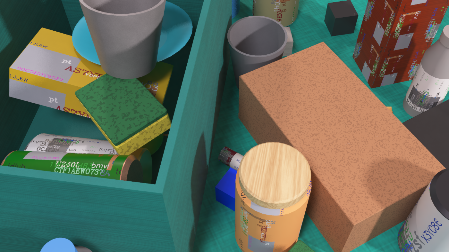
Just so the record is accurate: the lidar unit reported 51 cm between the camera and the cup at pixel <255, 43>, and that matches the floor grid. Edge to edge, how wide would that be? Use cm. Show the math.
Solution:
Depth ≈ 51.0 cm (your figure)
Edges: (231, 59), (281, 23)
Span in pixels = √((281 − 231)² + (59 − 23)²) = 62 px
Focal length ≈ 490 px
True span = depth × span in pixels / focal length = 51.0 × 62 / 490 = 6.5 cm
